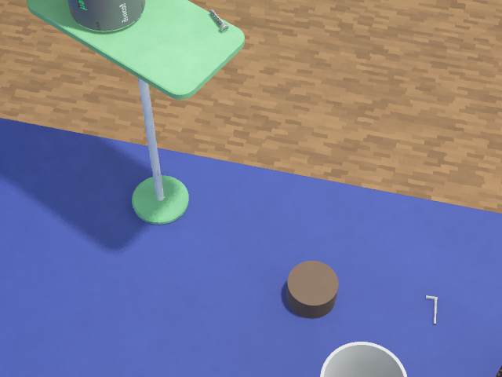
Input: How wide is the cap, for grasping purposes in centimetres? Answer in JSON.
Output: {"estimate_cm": 5}
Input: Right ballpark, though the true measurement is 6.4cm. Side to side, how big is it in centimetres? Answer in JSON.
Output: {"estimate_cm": 6.4}
